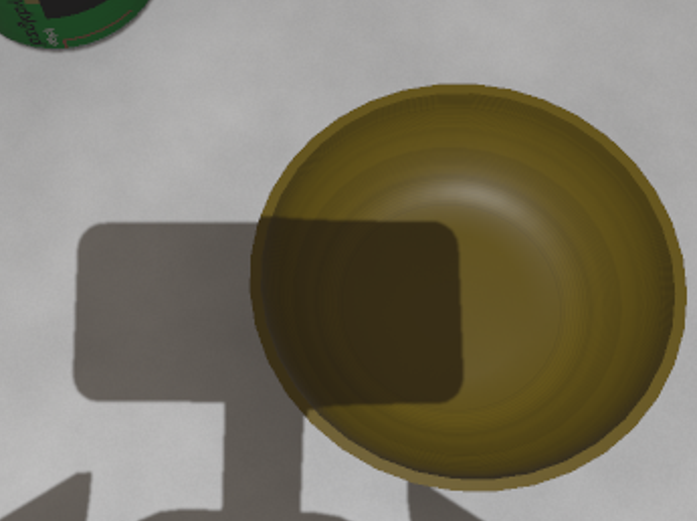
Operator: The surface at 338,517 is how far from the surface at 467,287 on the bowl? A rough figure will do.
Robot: 8 centimeters
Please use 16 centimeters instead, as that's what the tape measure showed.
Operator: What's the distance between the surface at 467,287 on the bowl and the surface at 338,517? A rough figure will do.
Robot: 16 centimeters
